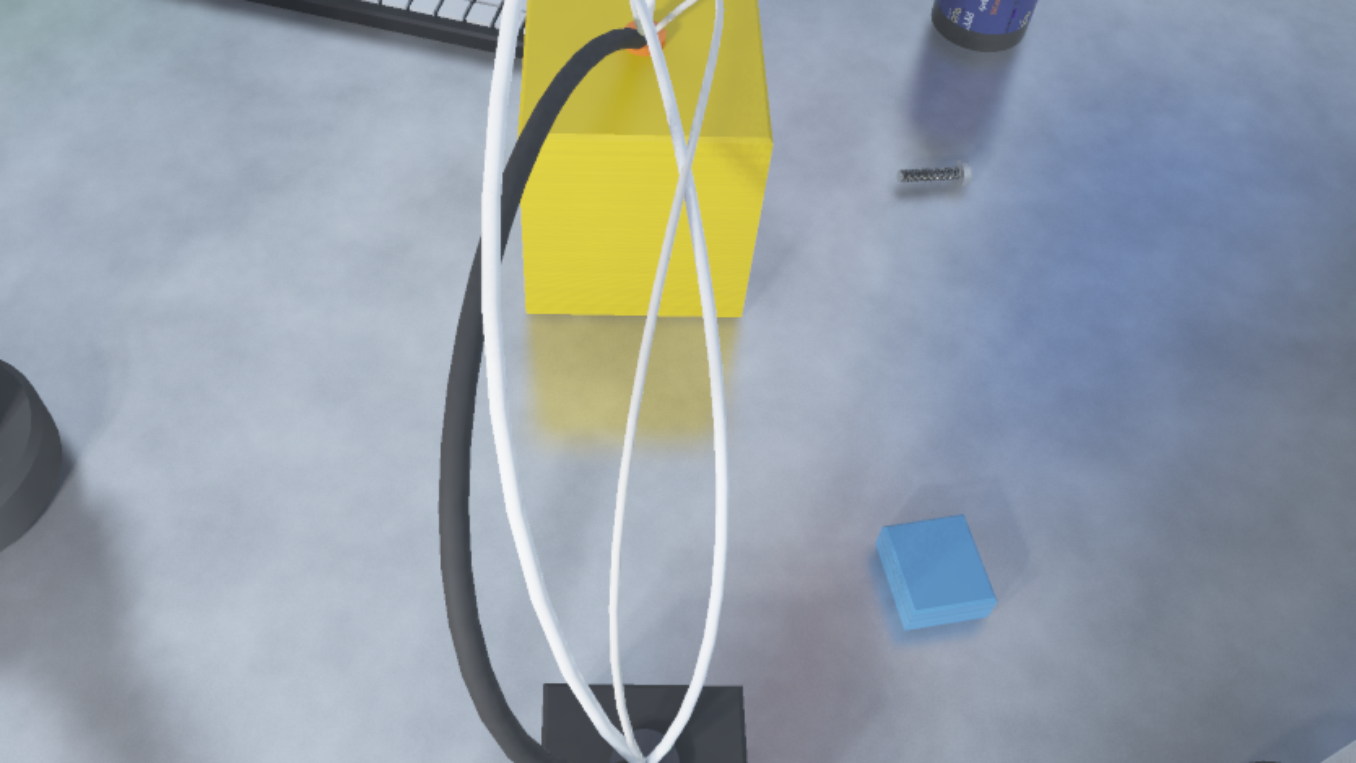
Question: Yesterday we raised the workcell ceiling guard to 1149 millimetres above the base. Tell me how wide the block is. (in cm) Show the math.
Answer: Distance ≈ 55.7 cm
Opposite edges: (889, 586), (979, 557)
Span in the image = √((979 − 889)² + (586 − 557)²) = 95 px
Focal length ≈ 1240 px
Physical span = distance × span in the image ÷ focal length = 55.7 × 95 ÷ 1240 = 4.3 cm
